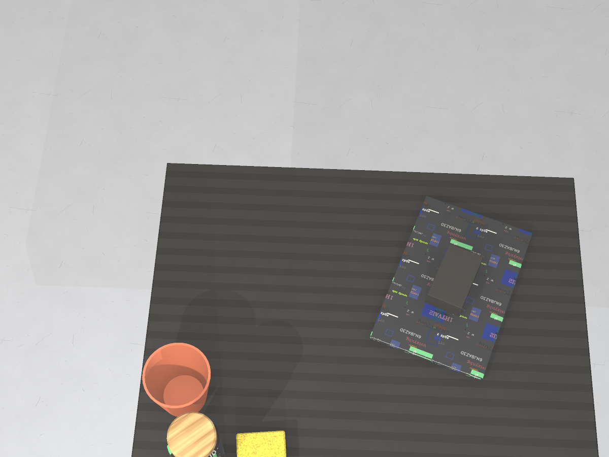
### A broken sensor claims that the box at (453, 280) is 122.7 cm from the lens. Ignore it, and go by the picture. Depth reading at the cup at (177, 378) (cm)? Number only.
130.5

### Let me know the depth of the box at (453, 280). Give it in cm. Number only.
133

